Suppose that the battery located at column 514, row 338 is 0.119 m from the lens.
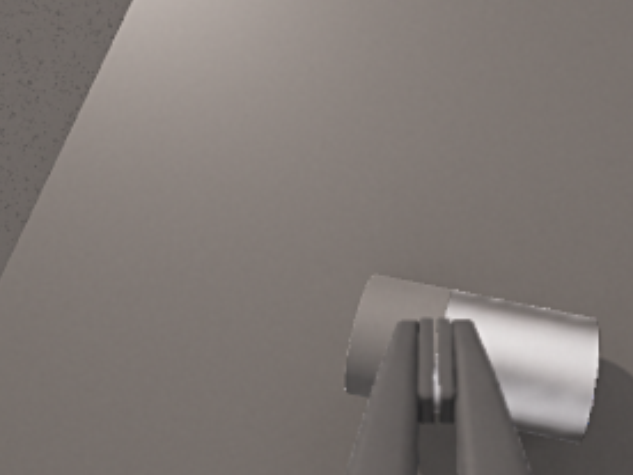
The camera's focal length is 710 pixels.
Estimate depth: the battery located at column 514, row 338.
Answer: 0.119 m.
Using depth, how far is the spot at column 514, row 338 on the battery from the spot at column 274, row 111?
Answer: 0.073 m.
